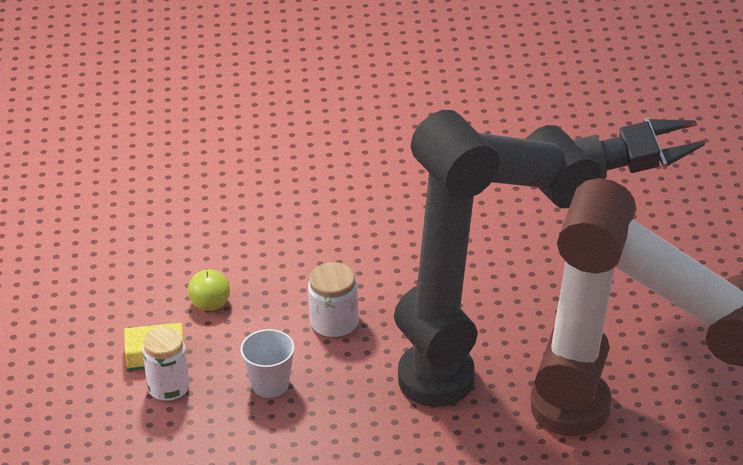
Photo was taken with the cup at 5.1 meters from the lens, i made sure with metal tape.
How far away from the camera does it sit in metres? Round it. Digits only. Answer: 5.1
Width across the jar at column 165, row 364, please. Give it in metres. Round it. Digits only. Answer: 0.1
